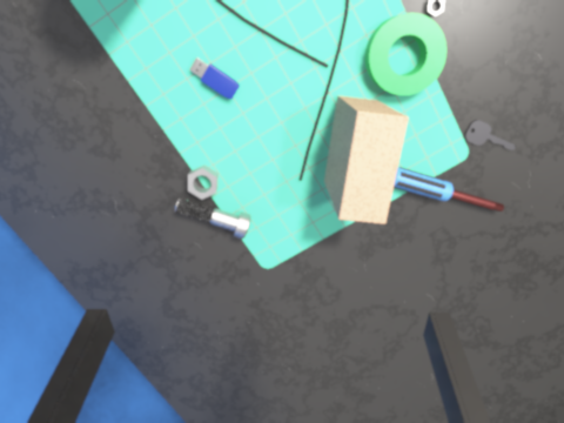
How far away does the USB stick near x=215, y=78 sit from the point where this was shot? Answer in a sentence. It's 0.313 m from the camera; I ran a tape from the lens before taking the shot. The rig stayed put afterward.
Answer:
It's 0.313 m away.
